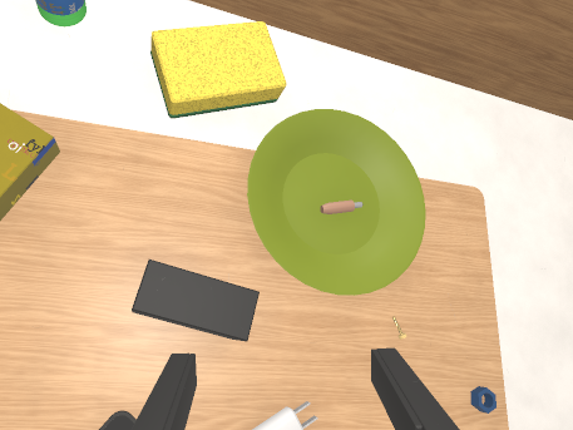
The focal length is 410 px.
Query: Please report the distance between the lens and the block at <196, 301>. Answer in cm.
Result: Approximately 29.2cm.
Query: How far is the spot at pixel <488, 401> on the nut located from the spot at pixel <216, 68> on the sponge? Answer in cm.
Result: The distance is about 40cm.
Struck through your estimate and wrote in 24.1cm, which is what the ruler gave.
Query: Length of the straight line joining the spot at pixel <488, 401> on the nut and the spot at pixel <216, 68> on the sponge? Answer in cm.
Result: Based on your figure, 24.1cm.
